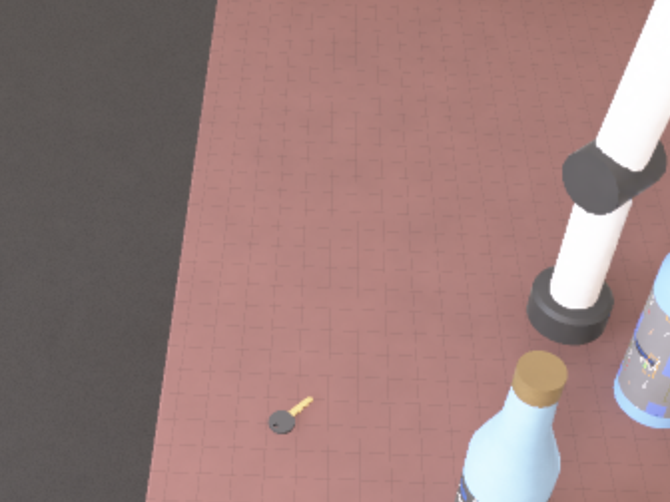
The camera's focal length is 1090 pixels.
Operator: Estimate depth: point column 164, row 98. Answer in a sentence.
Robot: The range from the camera to point column 164, row 98 is 2.149 m.
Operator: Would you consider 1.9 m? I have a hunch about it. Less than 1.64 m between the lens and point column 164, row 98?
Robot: no
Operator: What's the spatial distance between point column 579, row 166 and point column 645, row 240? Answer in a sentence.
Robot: As the crow flies, point column 579, row 166 to point column 645, row 240 is 0.251 m.
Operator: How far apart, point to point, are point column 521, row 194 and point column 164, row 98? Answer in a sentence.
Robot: Measured in 3D, the distance from point column 521, row 194 to point column 164, row 98 is 1.205 m.
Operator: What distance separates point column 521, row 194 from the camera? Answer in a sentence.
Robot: Relative to the camera, point column 521, row 194 sits at a depth of 1.092 m.
